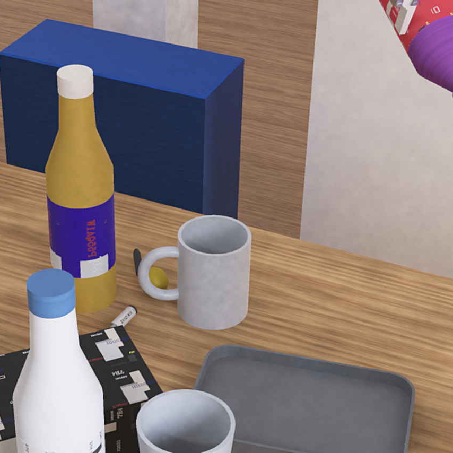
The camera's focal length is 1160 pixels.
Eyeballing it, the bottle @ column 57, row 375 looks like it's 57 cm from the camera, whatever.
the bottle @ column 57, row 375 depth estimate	74.4 cm.
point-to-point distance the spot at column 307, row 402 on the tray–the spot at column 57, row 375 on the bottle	29.9 cm.
